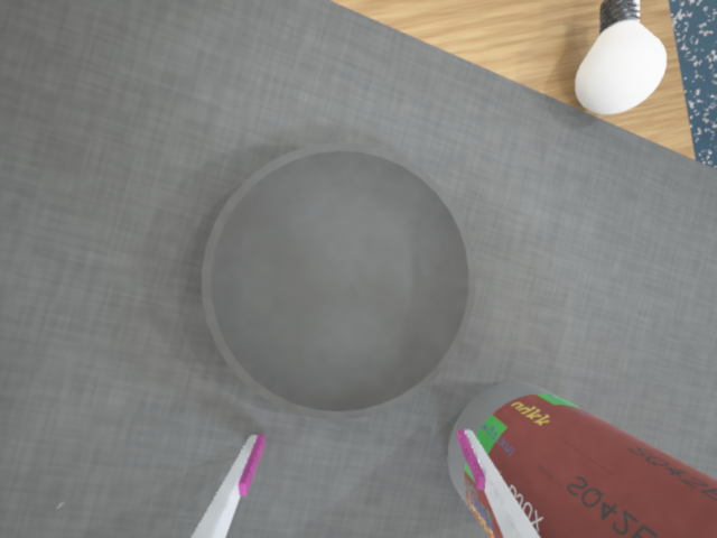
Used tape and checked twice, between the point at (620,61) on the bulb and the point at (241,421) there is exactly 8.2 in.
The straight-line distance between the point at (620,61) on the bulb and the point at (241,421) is 8.2 in.
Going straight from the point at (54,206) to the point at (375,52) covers 5.3 in.
